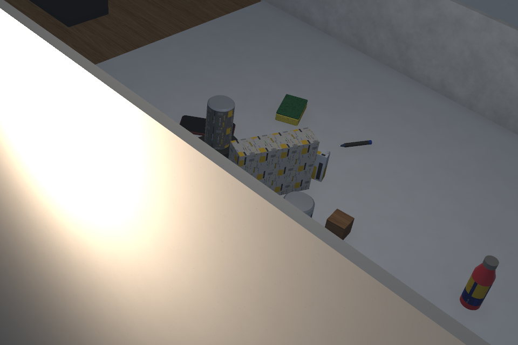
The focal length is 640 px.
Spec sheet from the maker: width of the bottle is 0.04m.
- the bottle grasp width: 0.04m.
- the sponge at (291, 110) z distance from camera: 1.65m.
